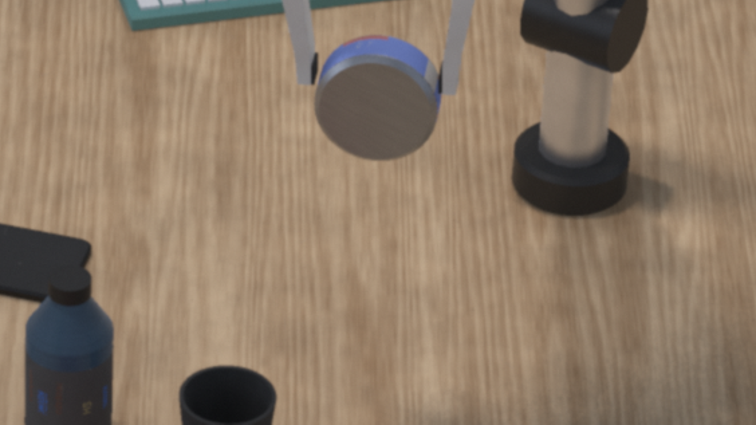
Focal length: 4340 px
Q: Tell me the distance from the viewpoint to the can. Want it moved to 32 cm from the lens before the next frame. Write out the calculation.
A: Real size: about 8.4 cm
Endpoints: (319, 78), (436, 117)
Size in pixels = sqrt((436 - 319)^2 + (117 - 78)^2) = 123 px
Depth = focal length * real size / size in pixels = 4340 * 8.4 / 123 = 296.4 cm
